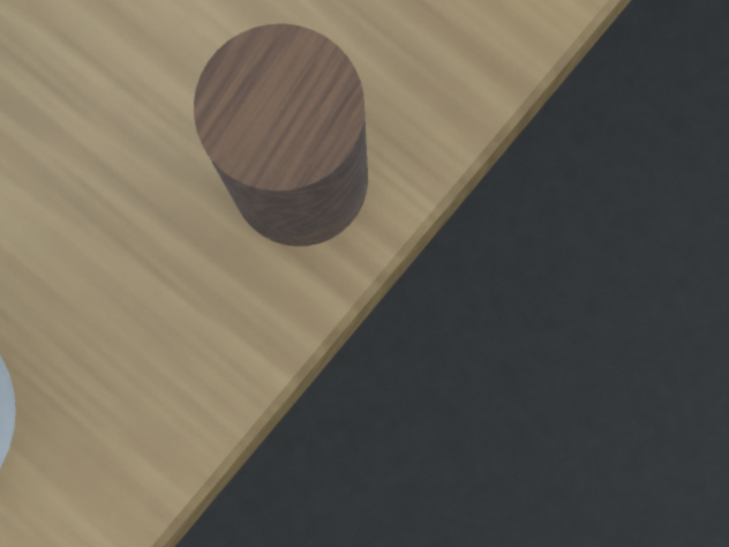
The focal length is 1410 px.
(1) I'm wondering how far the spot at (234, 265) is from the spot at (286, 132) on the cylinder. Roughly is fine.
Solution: Measured point to point, the spot at (286, 132) on the cylinder and the spot at (234, 265) are 7 cm apart.
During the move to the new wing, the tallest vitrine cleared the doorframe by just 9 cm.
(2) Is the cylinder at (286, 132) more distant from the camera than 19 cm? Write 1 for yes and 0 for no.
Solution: 1
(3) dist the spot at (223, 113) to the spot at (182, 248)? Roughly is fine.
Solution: Between the spot at (223, 113) and the spot at (182, 248), the distance is 7 cm.
